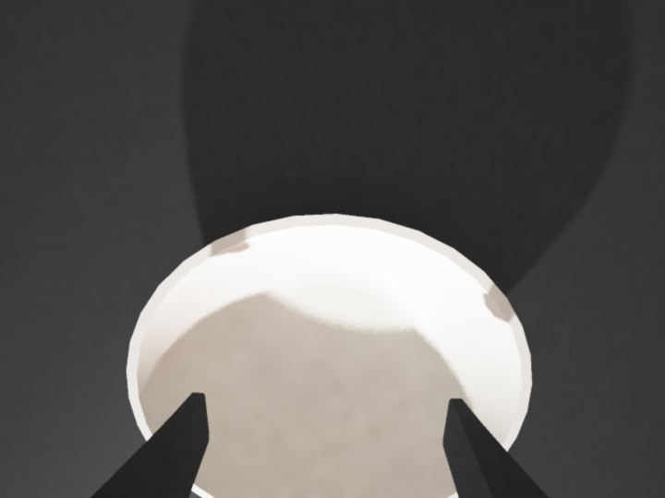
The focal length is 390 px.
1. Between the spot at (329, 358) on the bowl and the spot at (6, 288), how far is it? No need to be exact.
13 cm
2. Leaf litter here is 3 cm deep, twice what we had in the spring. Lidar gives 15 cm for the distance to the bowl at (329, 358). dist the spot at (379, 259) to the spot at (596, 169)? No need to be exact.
8 cm
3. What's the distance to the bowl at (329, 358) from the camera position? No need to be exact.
15 cm
